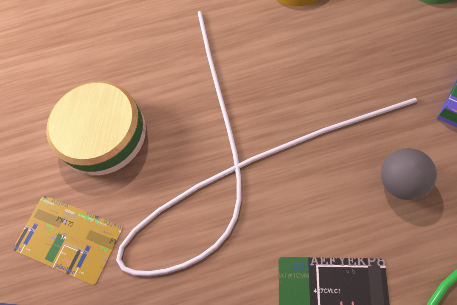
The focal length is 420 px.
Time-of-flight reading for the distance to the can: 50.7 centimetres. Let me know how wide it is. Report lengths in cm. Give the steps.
Depth ~ 50.7 cm (given)
Endpoints: (64, 161), (130, 95)
Apparent size = sqrt((130 - 64)**2 + (161 - 95)**2) = 93 px
Physical size = depth * apparent size / focal length = 50.7 * 93 / 420 = 11.2 cm
